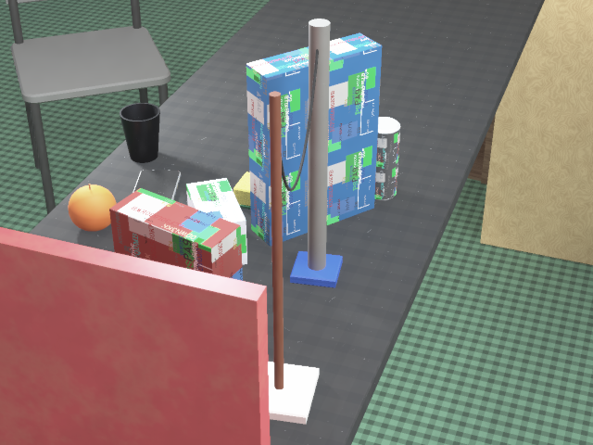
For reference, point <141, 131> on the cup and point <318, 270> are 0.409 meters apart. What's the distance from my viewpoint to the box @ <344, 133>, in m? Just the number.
1.411
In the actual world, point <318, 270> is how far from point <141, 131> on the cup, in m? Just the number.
0.409
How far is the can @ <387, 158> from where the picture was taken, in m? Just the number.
1.491
